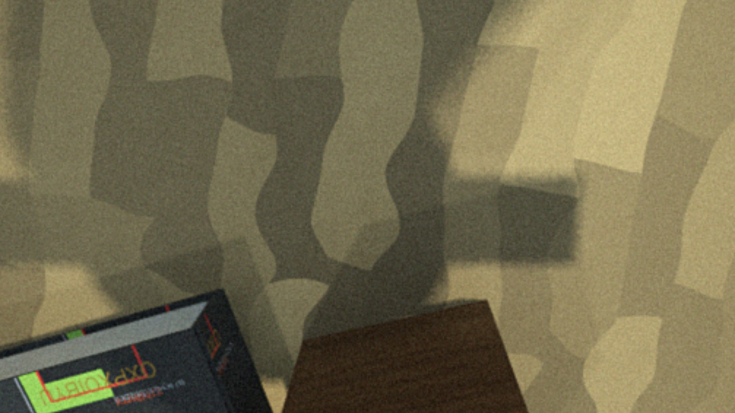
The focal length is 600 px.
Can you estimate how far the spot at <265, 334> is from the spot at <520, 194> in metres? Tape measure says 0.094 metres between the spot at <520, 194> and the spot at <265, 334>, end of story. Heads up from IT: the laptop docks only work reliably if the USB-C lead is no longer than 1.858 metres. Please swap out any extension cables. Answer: 0.094 metres
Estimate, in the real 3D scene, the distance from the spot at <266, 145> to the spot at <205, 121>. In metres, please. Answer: 0.02 metres
